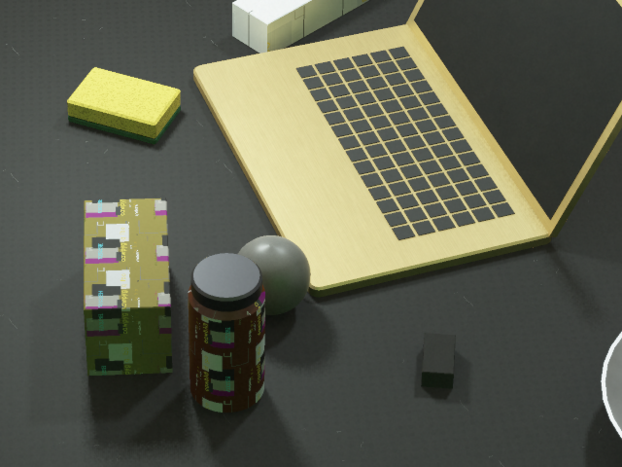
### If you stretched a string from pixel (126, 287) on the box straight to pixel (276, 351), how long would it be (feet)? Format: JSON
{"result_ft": 0.5}

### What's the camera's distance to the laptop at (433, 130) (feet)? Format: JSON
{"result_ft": 6.8}

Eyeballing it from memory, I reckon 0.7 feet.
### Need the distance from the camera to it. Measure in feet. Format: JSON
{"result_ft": 6.8}

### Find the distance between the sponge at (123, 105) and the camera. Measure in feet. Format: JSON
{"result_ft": 6.7}

